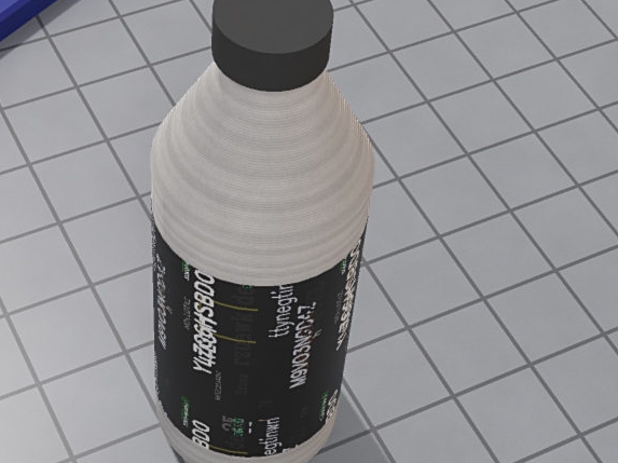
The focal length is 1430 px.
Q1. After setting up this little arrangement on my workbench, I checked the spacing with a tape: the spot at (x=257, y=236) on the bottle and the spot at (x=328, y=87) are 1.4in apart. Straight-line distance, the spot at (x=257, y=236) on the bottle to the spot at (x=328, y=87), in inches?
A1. 1.4in

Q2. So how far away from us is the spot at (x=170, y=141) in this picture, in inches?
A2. approximately 12.5in

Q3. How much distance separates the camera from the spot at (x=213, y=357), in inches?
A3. approximately 13.7in

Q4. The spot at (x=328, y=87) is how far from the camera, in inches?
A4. approximately 12.1in

